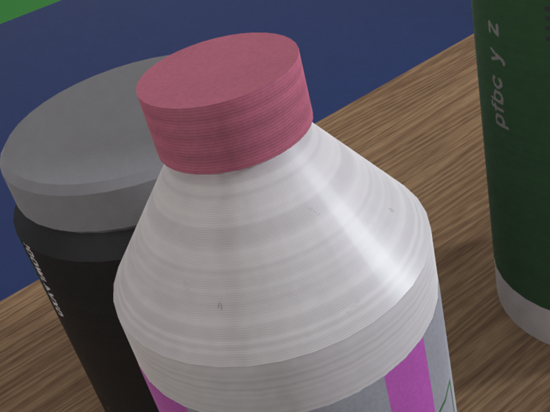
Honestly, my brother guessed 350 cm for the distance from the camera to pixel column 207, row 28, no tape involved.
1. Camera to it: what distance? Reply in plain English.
Estimated at 351.6 cm.
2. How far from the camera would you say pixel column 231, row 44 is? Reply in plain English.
Maybe 14.8 cm.
